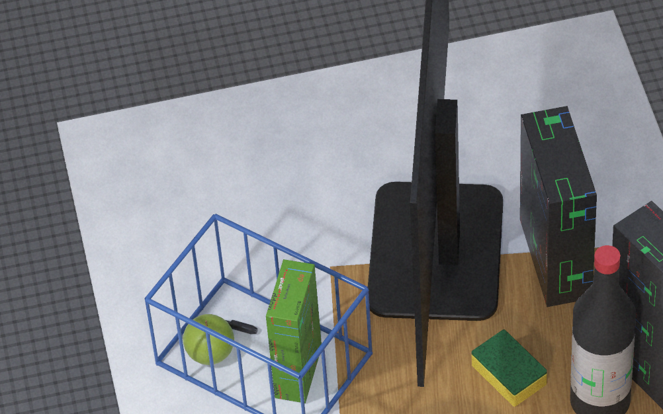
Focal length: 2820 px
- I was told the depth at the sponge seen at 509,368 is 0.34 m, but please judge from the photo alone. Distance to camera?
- about 3.55 m
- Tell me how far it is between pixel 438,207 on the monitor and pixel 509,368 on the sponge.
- about 0.22 m
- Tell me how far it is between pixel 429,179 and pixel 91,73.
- about 1.53 m
